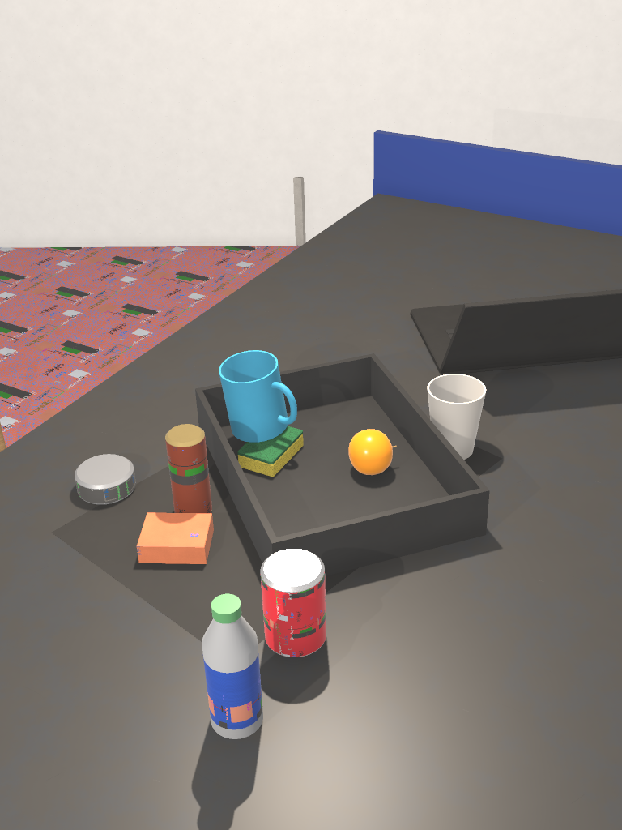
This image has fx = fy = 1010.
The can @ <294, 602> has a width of 0.072 metres.
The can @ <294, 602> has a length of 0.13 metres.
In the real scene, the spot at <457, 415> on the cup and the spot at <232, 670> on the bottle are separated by 0.597 metres, point to point.
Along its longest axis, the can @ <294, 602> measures 0.13 metres.
